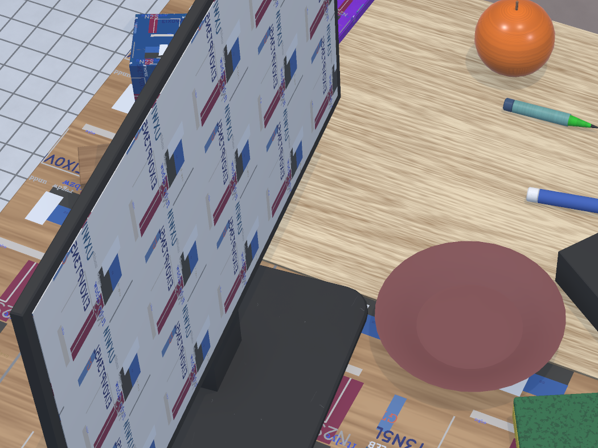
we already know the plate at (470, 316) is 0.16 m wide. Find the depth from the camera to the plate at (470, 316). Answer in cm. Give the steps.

Actual span = 16.0 cm, as given
Edges: (375, 312), (565, 320)
Span in the image = sqrt((565 - 375)^2 + (320 - 312)^2) = 190 px
Focal length: about 1710 px
Depth = focal length * actual span / span in the image = 1710 * 16.0 / 190 = 144.0 cm
